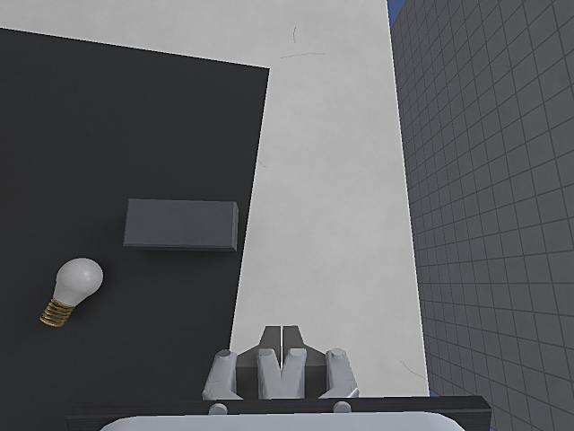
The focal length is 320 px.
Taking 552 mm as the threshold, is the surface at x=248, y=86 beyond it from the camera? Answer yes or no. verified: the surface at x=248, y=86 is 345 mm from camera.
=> no
